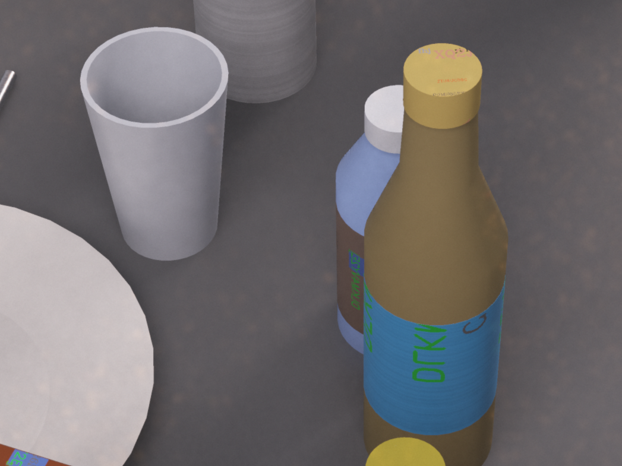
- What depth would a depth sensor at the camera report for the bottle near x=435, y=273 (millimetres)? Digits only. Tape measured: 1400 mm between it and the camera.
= 1400
